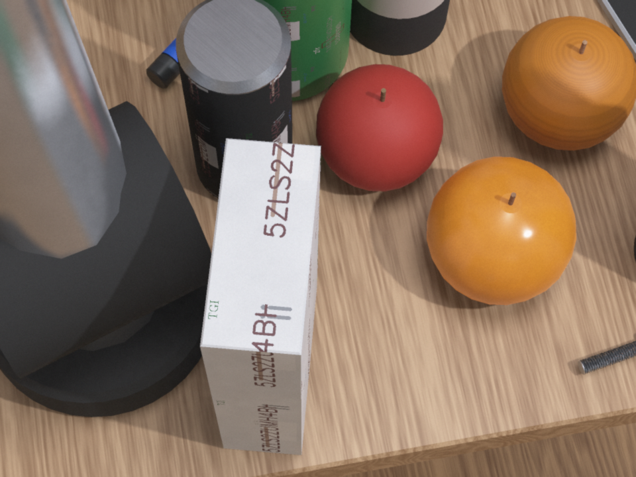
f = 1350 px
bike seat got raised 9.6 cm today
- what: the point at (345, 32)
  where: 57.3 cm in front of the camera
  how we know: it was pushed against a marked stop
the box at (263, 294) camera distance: 42.3 cm
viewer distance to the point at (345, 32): 57.3 cm
